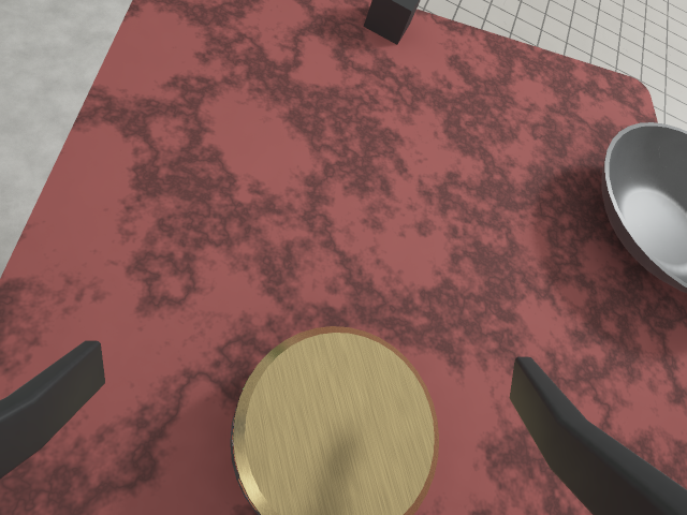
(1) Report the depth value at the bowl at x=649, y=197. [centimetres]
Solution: 33.7
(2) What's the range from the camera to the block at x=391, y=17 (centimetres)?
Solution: 32.9
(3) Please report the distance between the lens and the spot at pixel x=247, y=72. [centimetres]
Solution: 29.7
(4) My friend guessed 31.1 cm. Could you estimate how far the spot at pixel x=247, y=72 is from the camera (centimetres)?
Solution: 29.7
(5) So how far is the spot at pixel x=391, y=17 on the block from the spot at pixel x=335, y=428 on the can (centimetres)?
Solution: 27.8
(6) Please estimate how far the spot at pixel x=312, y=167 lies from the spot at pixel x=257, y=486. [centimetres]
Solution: 17.4
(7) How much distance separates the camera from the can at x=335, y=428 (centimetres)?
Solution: 18.5
